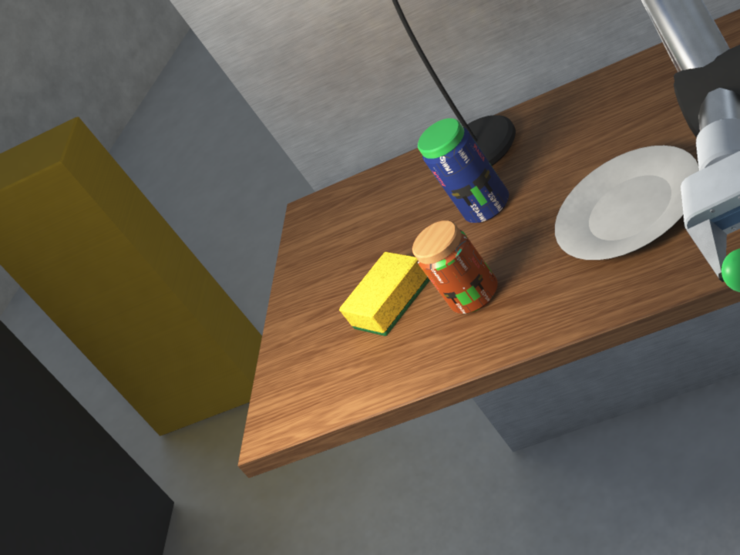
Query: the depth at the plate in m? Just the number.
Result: 2.17
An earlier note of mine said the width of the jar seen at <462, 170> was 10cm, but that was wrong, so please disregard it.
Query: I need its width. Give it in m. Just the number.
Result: 0.07
